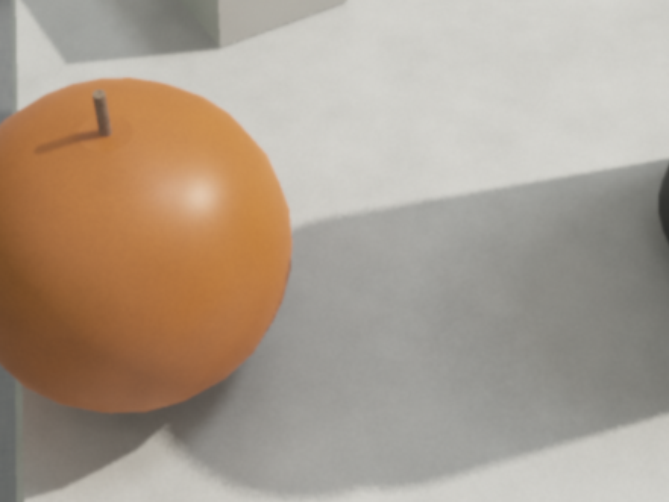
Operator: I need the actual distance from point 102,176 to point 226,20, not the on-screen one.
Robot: 13.5 cm
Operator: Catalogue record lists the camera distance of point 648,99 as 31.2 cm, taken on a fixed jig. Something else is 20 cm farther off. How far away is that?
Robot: 51.2 cm
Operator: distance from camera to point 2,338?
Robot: 19.5 cm
